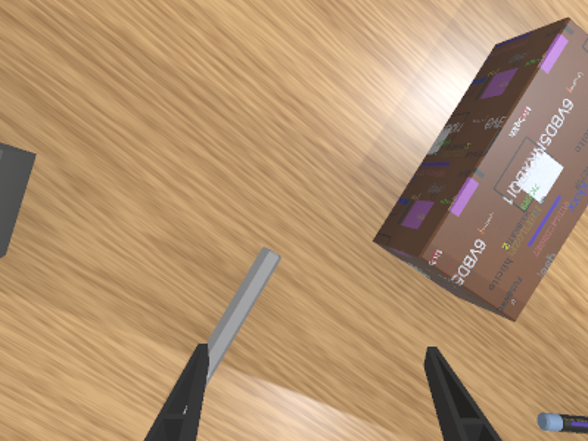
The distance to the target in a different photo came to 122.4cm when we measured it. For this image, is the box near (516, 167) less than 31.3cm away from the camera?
Yes
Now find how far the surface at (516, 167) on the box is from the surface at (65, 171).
Somewhere around 17.1cm.
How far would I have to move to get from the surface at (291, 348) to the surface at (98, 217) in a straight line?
Around 9.9cm, point to point.
